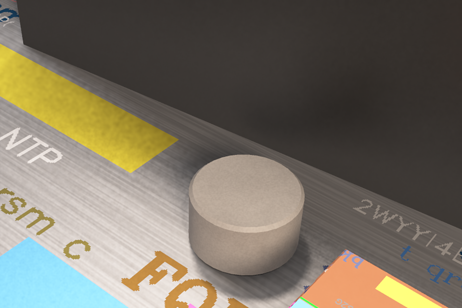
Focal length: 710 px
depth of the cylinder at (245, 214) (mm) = 250
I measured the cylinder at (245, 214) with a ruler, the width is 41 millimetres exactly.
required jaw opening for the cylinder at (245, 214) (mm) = 41
